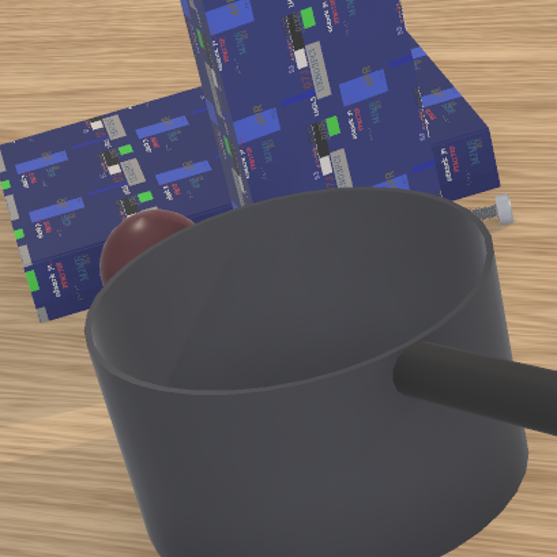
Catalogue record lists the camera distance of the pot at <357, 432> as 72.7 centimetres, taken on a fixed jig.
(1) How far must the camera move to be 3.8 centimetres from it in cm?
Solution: 68.9
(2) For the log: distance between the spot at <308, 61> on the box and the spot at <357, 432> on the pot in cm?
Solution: 18.4
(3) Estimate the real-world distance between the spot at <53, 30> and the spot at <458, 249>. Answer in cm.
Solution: 54
